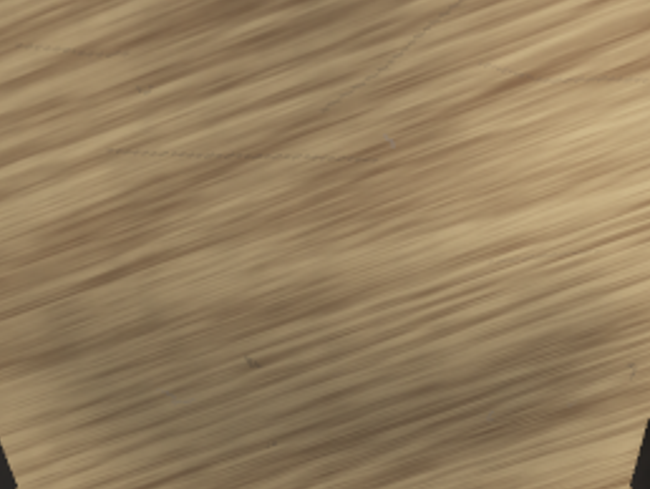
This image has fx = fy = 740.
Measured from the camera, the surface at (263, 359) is 19 centimeters away.
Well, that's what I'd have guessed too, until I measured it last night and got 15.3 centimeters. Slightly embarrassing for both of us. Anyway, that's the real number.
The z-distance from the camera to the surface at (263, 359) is 15.3 centimeters.
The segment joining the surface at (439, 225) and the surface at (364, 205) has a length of 1.5 centimeters.
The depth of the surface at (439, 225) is 13.6 centimeters.
